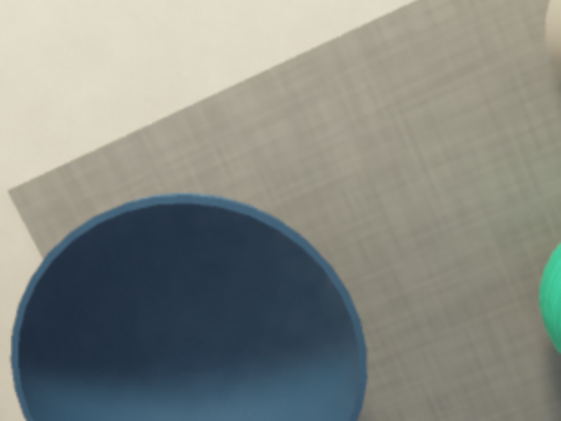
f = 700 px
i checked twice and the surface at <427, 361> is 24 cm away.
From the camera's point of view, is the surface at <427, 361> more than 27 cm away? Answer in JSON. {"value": false}
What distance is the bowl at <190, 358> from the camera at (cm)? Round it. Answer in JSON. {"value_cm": 23}
